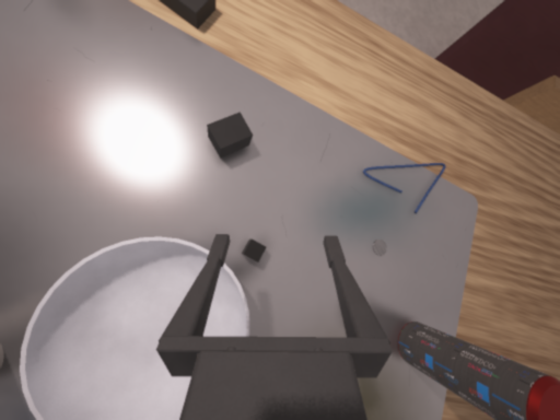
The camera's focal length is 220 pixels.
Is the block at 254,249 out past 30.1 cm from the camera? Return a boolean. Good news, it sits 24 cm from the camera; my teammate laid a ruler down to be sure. false
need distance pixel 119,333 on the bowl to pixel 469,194 50.5 cm
